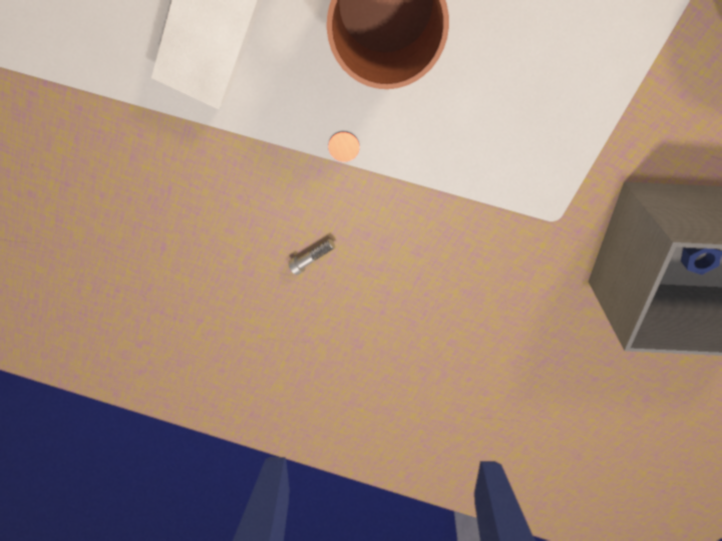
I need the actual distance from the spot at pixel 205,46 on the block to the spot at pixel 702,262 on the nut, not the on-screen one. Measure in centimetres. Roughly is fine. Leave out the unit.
44

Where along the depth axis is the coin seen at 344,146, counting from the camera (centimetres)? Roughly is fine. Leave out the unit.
42

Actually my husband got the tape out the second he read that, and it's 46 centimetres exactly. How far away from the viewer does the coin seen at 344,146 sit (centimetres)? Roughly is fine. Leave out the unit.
46

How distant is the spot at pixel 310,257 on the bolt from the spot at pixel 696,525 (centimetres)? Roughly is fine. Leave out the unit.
72

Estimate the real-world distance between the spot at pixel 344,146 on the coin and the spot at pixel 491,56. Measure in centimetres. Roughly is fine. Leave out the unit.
14

